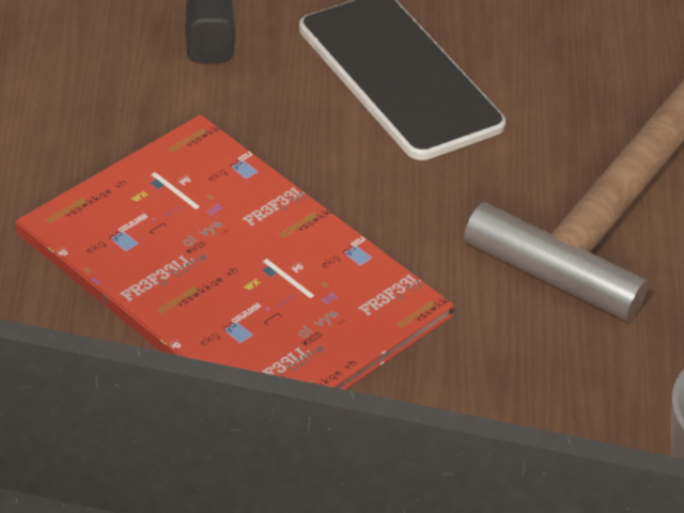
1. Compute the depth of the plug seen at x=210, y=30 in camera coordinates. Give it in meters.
roughly 1.64 meters
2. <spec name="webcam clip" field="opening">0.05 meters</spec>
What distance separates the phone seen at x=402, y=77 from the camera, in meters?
roughly 1.66 meters
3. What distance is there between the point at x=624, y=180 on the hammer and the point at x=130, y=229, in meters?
roughly 0.3 meters
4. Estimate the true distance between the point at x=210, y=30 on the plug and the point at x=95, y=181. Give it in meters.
roughly 0.14 meters
